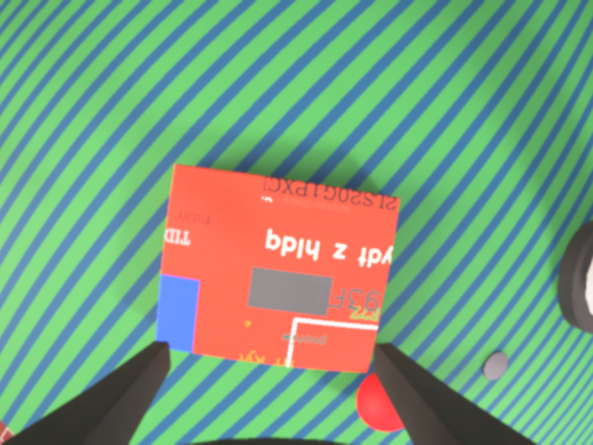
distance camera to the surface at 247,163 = 209 millimetres
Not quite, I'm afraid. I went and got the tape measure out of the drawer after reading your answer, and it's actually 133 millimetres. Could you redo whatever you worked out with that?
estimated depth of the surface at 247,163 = 133 millimetres
